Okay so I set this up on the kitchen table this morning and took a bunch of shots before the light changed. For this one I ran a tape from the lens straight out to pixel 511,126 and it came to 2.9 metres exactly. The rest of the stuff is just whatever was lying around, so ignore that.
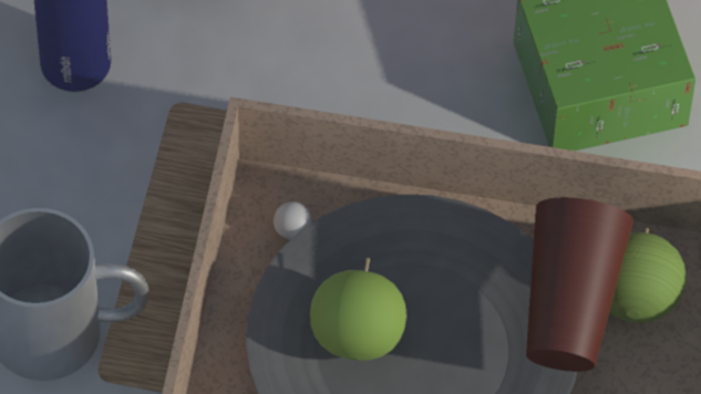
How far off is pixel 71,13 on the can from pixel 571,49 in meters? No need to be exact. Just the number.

0.4

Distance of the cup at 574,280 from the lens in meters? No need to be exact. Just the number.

2.7

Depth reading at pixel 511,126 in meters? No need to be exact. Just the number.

2.9

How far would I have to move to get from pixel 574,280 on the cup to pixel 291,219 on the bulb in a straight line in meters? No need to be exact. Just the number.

0.2

